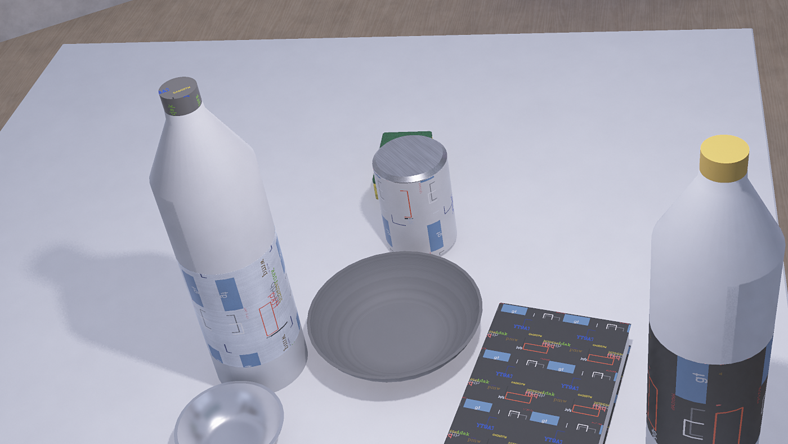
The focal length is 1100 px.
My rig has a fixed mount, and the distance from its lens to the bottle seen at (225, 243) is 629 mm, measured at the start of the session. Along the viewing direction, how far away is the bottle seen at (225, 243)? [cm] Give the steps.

Distance from the camera = 62.9 cm (from the question)
No estimate is needed, so the answer is 62.9 cm.
